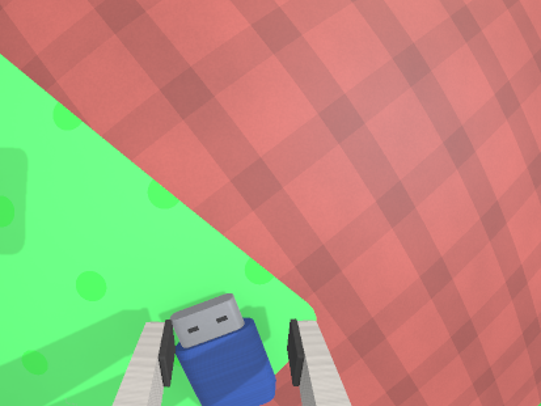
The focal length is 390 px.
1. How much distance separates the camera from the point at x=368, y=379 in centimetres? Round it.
Maybe 14 centimetres.
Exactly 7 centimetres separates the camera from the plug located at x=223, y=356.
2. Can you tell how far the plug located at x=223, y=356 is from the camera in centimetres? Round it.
That's 7 centimetres.
